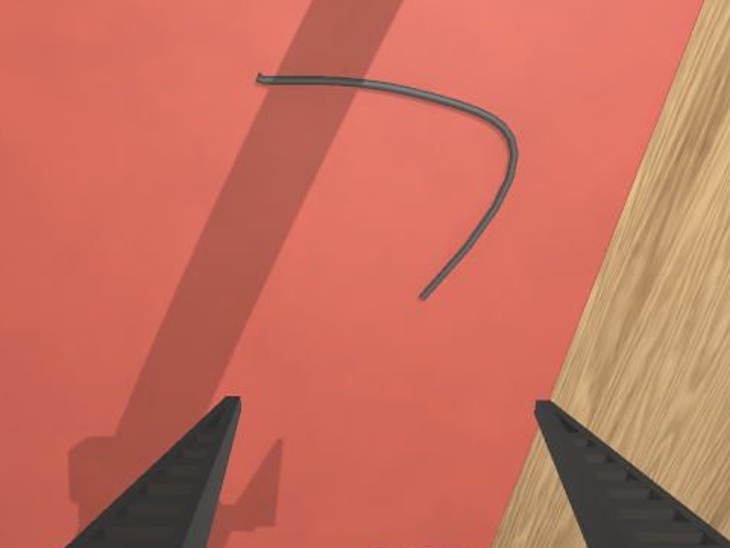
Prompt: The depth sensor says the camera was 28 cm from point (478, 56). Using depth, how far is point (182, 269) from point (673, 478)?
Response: 96.4 cm

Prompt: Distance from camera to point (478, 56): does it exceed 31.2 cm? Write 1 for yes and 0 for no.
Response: 0

